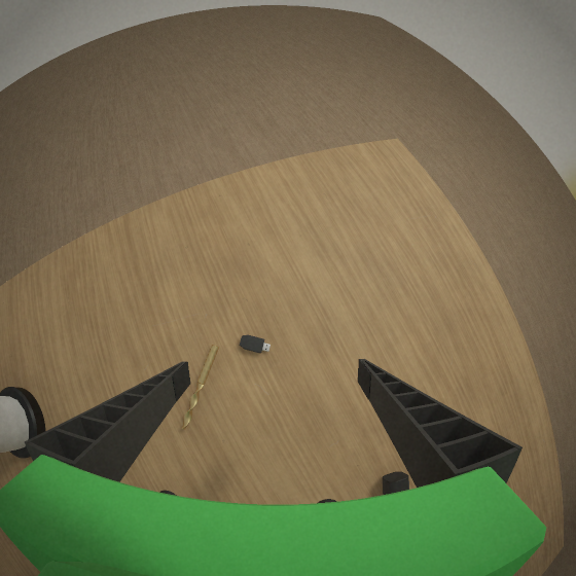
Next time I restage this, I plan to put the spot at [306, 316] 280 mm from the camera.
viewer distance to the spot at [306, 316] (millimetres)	291
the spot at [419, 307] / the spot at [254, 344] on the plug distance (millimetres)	207
